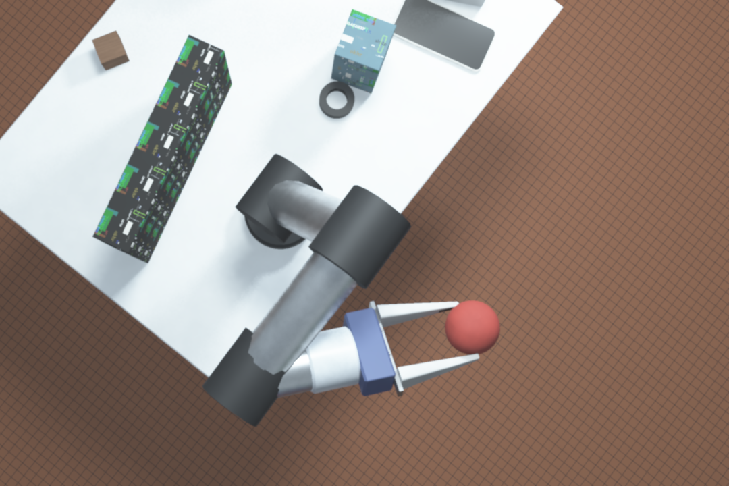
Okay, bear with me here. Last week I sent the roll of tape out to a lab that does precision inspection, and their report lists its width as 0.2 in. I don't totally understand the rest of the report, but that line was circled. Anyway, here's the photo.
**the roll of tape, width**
Roughly 0.2 feet. The 0.2 in figure must have the wrong number or unit.

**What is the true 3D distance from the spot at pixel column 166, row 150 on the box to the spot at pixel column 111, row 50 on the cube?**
Approx. 0.8 feet

